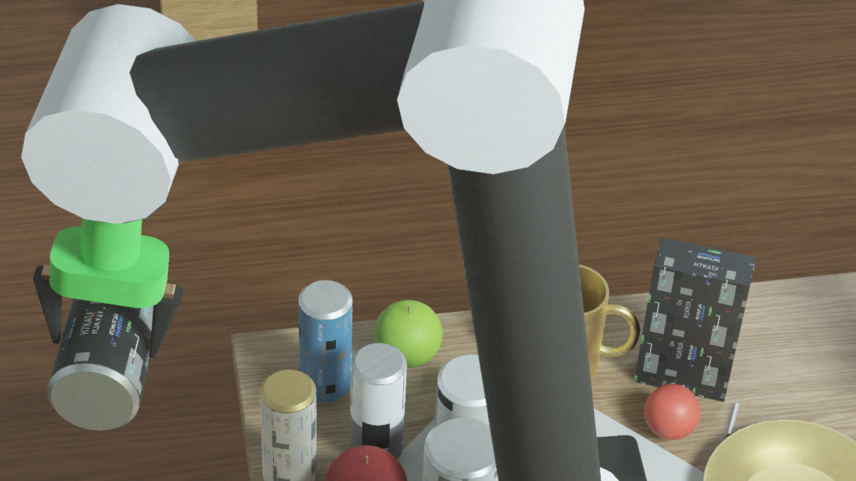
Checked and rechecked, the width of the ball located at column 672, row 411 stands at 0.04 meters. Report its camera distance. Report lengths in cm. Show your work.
Actual size = 4.0 cm (your figure)
Edges: (644, 411), (699, 411)
Size in the image = 699 - 644 = 55 px
Focal length: about 2020 px
Depth = focal length * actual size / size in the image = 2020 * 4.0 / 55 = 146.9 cm
